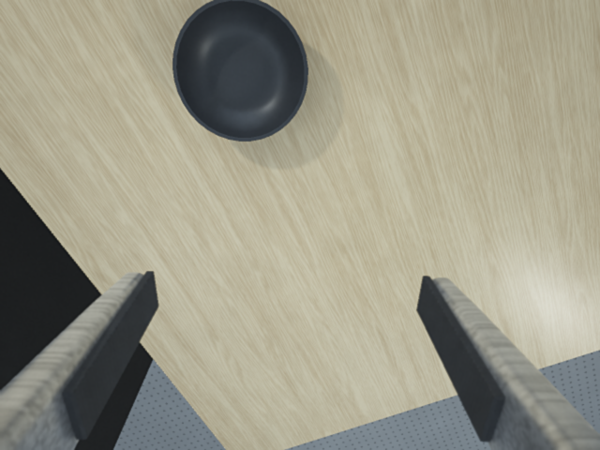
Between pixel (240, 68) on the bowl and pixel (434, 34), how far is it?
Approx. 0.162 m
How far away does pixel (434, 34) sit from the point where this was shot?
Approx. 0.308 m
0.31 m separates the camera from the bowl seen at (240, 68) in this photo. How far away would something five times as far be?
1.55 m
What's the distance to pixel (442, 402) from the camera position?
Approx. 1.657 m
